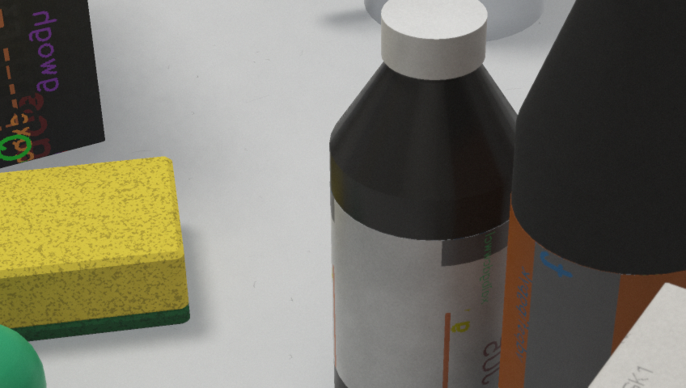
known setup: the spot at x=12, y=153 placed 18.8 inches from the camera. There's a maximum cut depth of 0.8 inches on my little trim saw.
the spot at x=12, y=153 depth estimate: 18.8 inches.
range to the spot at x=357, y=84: 20.5 inches.
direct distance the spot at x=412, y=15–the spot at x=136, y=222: 4.8 inches.
